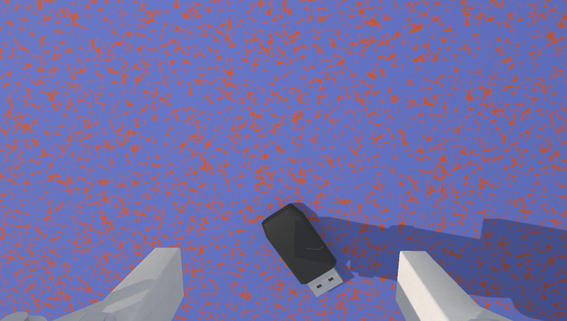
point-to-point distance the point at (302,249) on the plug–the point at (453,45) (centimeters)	10.3
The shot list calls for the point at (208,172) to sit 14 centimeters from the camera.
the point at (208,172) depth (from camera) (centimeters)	14.2
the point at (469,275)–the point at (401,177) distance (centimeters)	5.7
